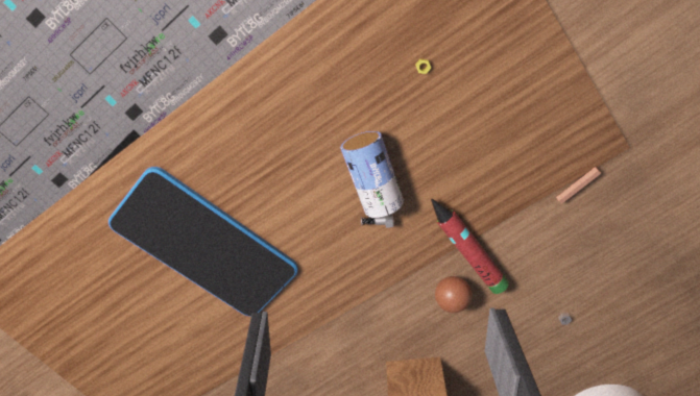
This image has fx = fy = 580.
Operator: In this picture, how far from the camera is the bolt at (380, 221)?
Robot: 49.2cm
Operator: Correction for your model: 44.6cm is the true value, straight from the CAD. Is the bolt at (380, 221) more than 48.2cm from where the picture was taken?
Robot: no
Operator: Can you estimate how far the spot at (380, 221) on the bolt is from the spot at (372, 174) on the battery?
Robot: 5.4cm
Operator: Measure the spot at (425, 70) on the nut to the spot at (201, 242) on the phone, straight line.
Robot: 21.7cm
